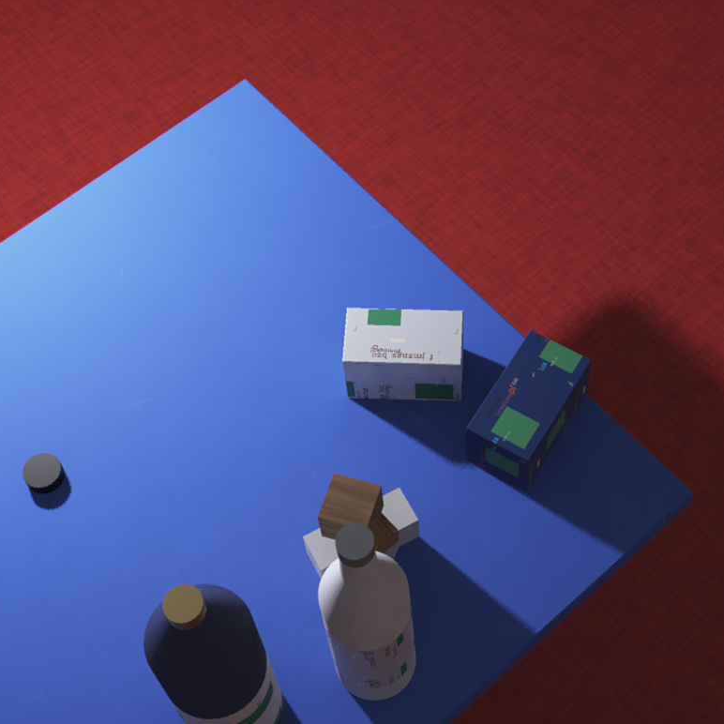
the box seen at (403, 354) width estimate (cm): 11.9
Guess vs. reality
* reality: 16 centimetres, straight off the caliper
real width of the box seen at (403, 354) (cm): 16
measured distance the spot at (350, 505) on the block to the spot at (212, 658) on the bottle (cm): 29
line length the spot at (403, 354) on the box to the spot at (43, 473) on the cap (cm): 51.2
